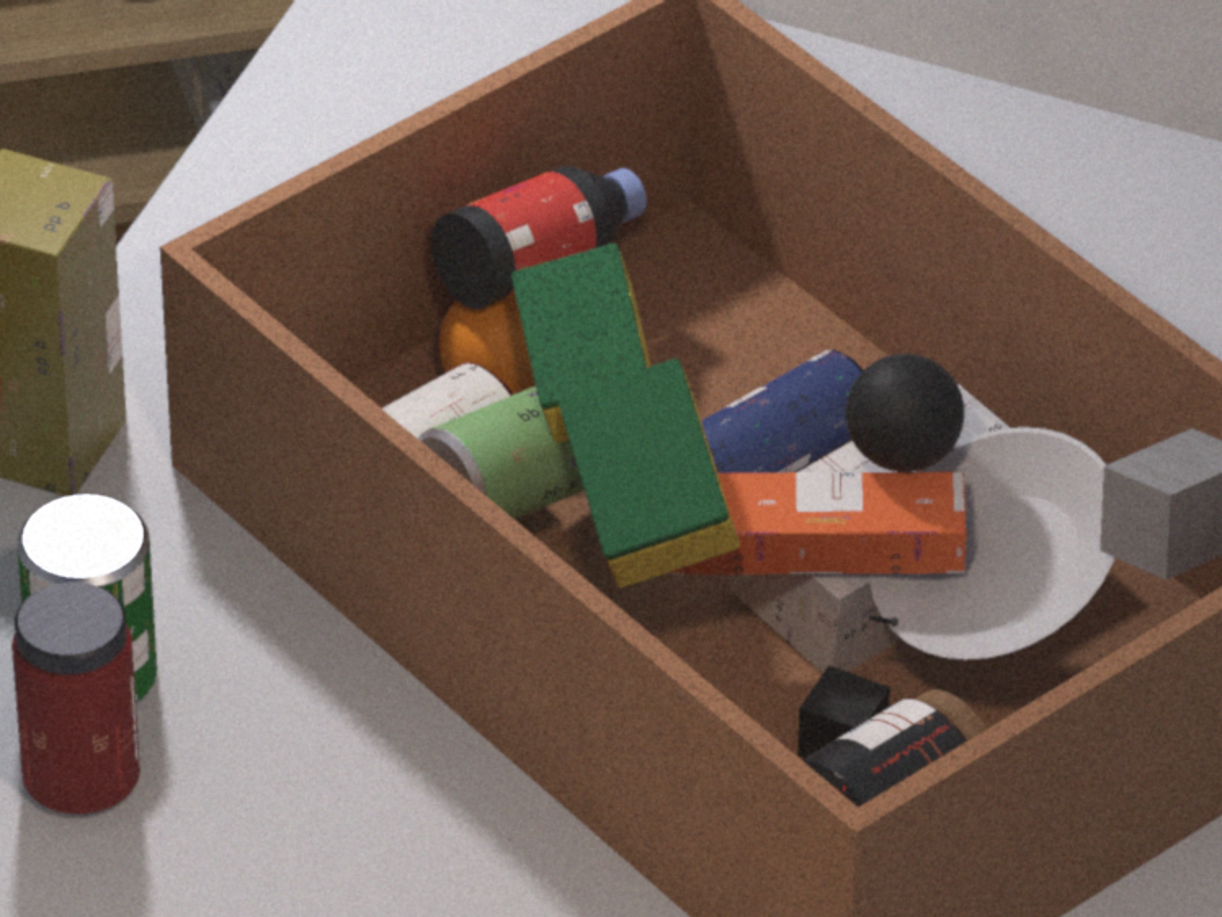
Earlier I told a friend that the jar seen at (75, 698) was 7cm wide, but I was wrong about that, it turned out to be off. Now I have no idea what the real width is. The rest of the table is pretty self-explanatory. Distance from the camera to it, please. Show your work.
Actual size ≈ 6.4 cm
Edges: (17, 702), (134, 693)
Size in pixels = √((134 - 17)² + (702 - 693)²) = 117 px
Focal length ≈ 6550 px
Depth = focal length × actual size / size in pixels = 6550 × 6.4 / 117 = 358.3 cm
